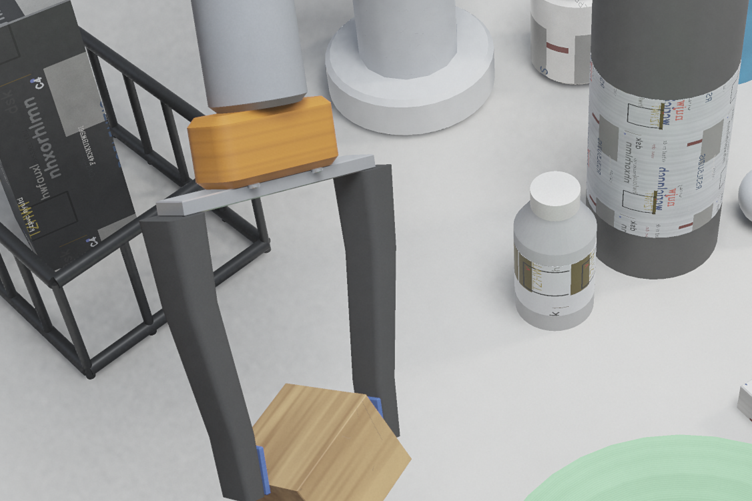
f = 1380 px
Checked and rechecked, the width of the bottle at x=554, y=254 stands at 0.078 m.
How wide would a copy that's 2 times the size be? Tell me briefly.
That would be 0.156 m.
